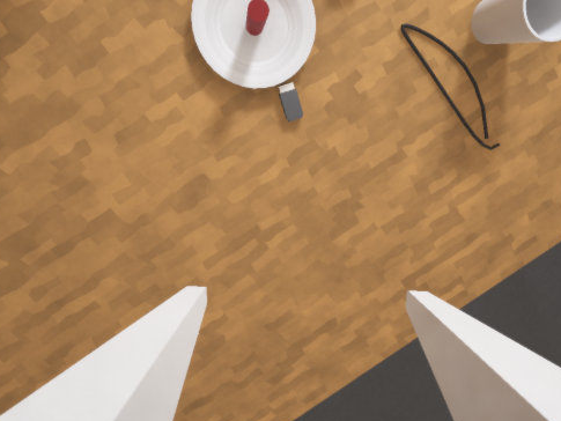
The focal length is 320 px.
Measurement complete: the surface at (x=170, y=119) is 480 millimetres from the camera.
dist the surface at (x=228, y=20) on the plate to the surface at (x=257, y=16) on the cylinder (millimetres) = 93
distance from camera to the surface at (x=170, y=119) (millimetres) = 480
